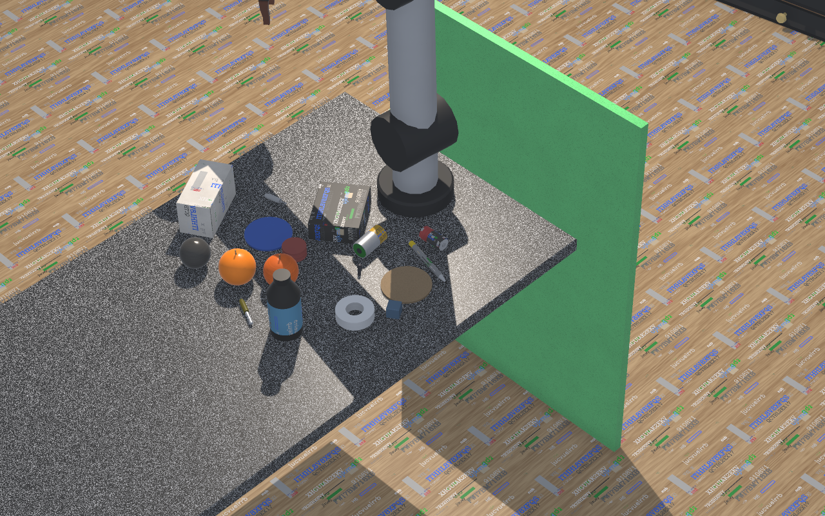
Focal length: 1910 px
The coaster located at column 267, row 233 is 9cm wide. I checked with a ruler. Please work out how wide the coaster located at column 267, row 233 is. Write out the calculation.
Physical size ≈ 9.0 cm (from the question)
Answer: 9.0 cm
